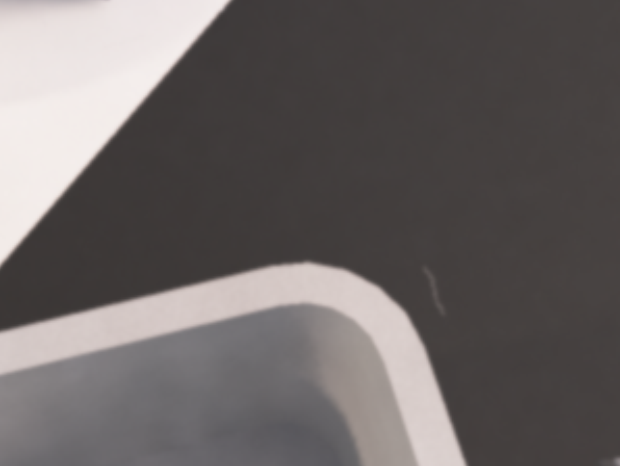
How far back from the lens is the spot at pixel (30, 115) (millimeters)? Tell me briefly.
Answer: The range from the camera to the spot at pixel (30, 115) is 317 millimetres.
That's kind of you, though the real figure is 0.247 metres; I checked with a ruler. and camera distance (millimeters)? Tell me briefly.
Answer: The distance from the camera to the spot at pixel (30, 115) is 247 millimetres.
